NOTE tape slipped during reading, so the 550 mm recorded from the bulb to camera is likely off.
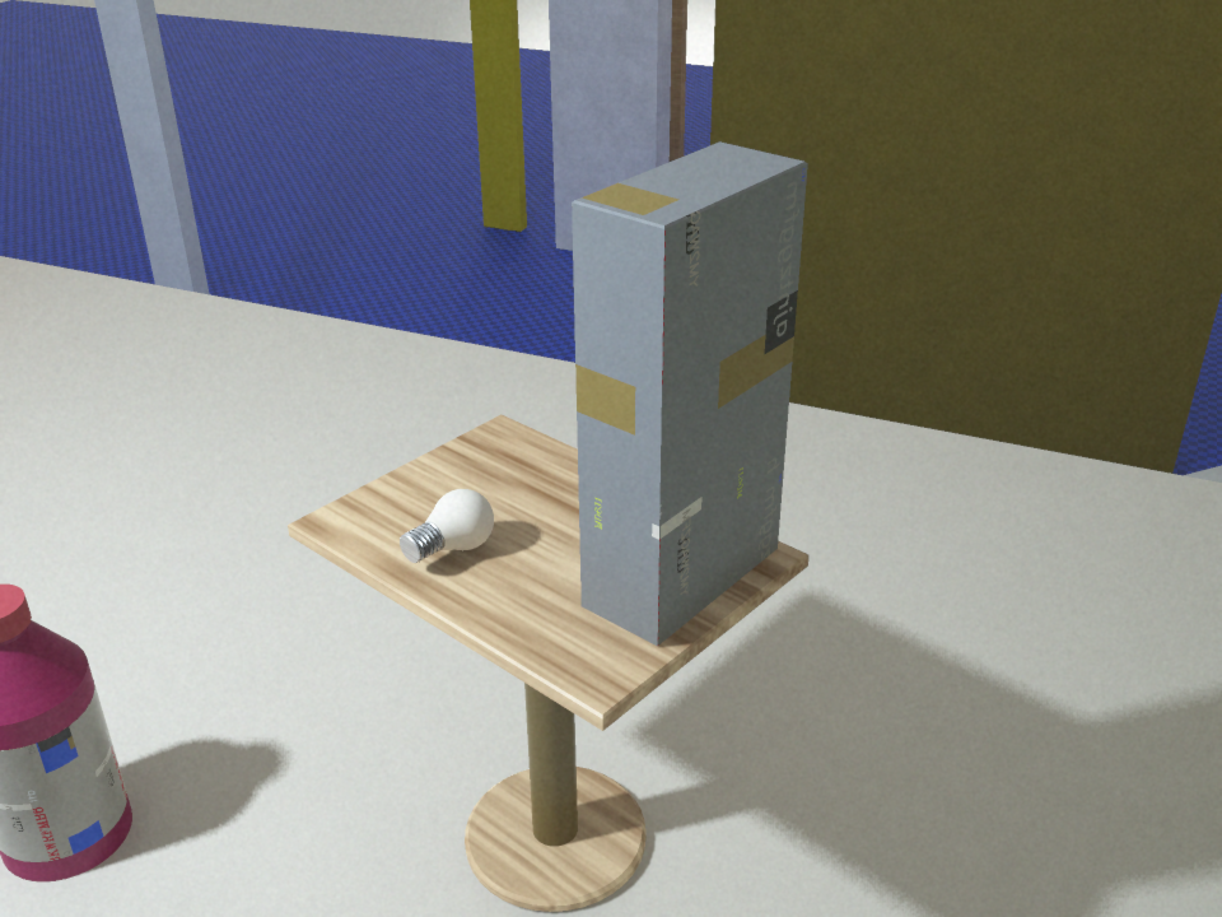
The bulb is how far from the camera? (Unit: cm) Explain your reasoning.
Real size ≈ 3.9 cm
Edges: (418, 562), (484, 498)
Apparent size = √((484 − 418)² + (562 − 498)²) = 92 px
Focal length ≈ 1230 px
Distance = focal length × real size / apparent size = 1230 × 3.9 / 92 = 52.1 cm
